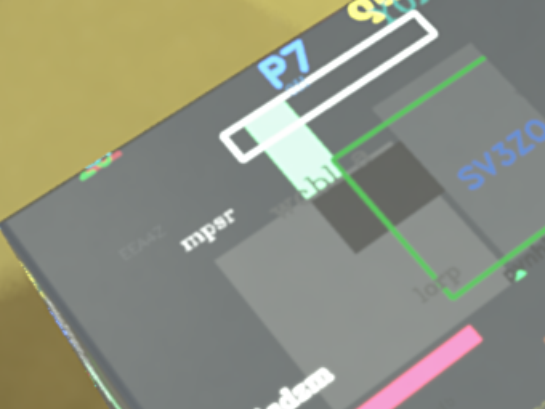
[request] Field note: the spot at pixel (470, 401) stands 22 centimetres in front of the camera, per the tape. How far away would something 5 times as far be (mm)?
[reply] 1100
